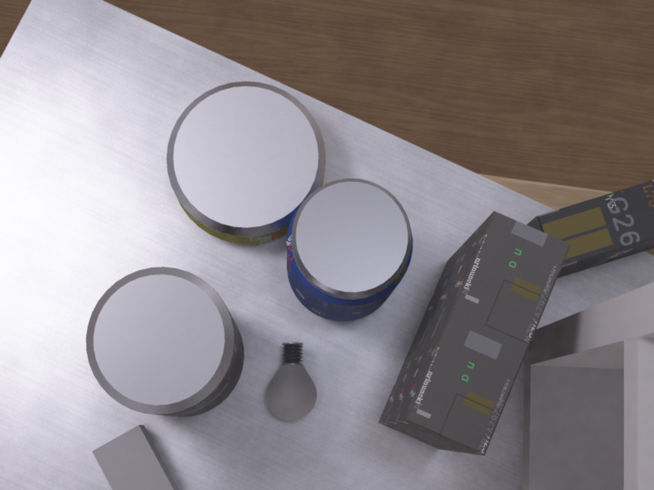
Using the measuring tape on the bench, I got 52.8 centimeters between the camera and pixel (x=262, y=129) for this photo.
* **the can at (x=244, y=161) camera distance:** 52.6 centimeters
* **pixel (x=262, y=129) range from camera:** 52.8 centimeters
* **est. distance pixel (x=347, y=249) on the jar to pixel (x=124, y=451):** 14.3 centimeters
